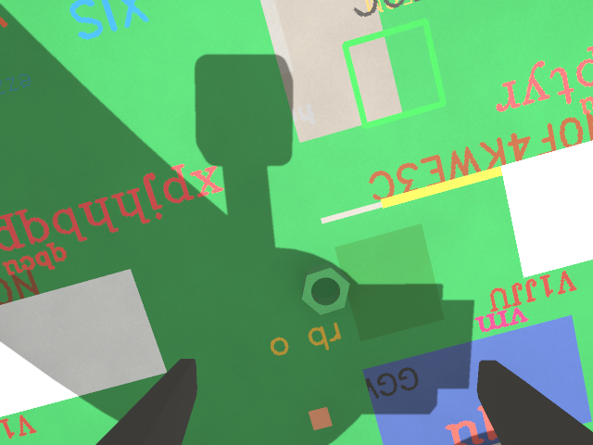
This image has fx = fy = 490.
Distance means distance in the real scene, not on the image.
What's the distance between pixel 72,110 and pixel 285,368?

12.5 cm.

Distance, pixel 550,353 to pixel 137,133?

17.9 cm.

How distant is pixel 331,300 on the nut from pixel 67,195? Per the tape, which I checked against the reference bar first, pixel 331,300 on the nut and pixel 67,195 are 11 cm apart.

11 cm.

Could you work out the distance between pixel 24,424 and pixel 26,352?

3.2 cm.

